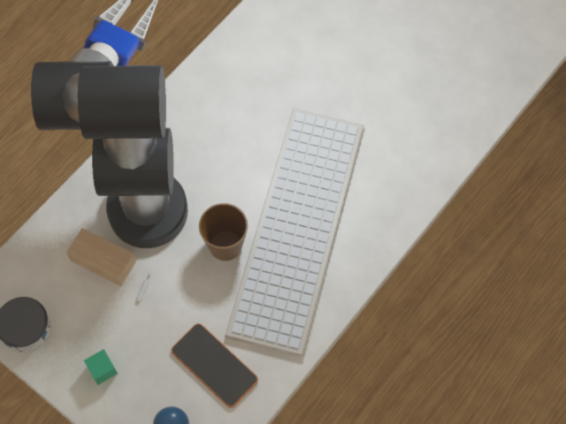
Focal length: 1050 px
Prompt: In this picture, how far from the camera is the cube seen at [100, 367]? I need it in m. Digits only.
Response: 1.65

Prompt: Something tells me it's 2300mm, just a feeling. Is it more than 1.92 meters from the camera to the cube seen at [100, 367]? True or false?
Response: False

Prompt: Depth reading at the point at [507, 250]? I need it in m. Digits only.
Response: 2.62

